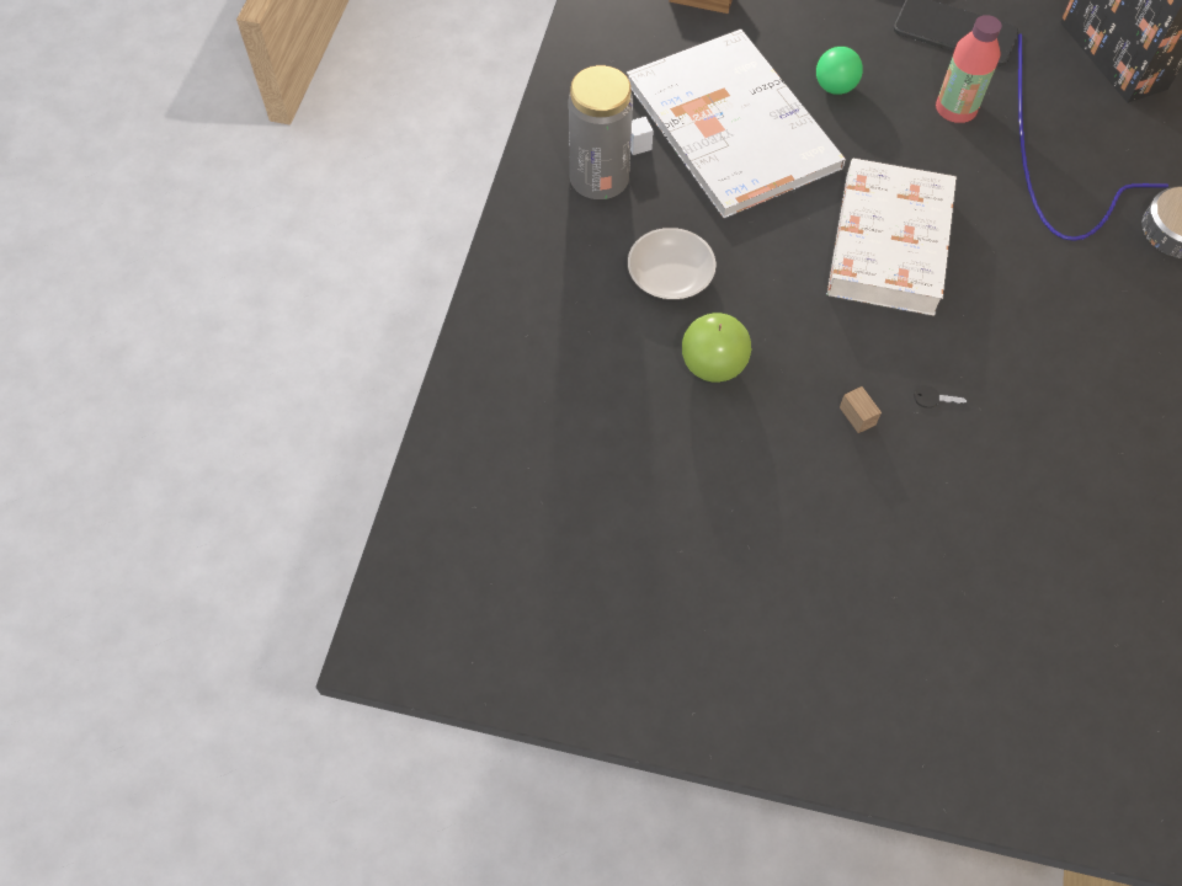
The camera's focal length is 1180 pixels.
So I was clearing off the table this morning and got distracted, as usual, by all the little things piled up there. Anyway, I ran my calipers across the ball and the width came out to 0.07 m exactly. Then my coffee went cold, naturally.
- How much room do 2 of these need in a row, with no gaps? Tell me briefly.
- It works out to 0.14 m.
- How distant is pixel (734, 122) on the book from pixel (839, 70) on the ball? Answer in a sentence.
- In the real scene, pixel (839, 70) on the ball and pixel (734, 122) on the book are separated by 0.18 m, point to point.
